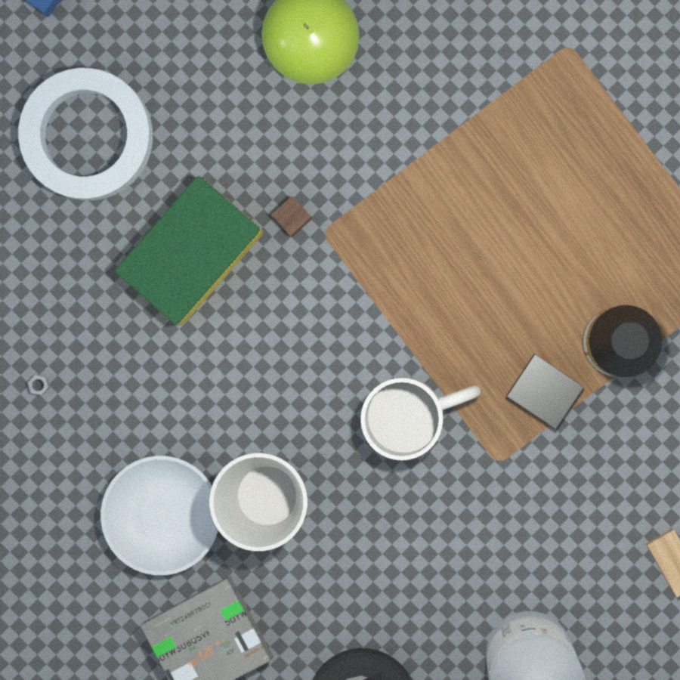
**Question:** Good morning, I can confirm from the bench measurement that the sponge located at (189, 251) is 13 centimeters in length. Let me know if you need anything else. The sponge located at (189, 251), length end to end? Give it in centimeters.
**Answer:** 13

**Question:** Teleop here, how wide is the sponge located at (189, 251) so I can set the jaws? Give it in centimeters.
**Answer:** 9

